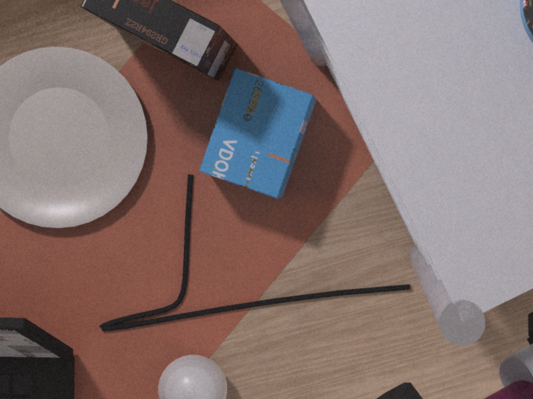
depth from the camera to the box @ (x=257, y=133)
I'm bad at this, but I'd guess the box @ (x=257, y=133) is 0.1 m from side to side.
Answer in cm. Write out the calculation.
Real size: about 6.9 cm
Edge pixels: (217, 119), (298, 147)
Size in pixels = sqrt((298 - 217)^2 + (147 - 119)^2) = 86 px
Focal length: about 1680 px
Distance = focal length * real size / size in pixels = 1680 * 6.9 / 86 = 134.8 cm
